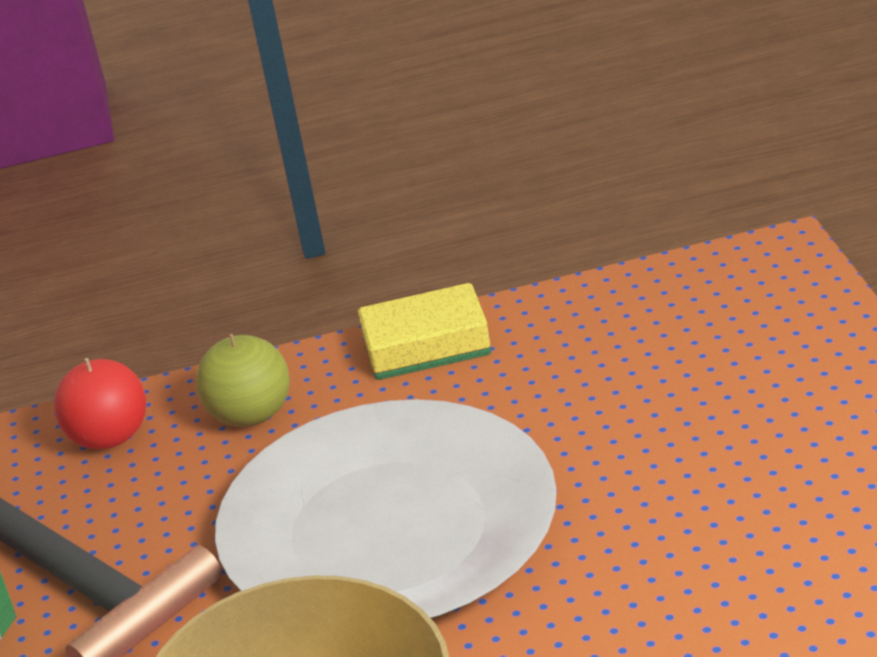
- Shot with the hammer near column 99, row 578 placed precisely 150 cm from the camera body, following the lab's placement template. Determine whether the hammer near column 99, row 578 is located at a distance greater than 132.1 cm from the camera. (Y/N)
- Y
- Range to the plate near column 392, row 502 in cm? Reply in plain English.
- The plate near column 392, row 502 sits 155 cm from the camera.
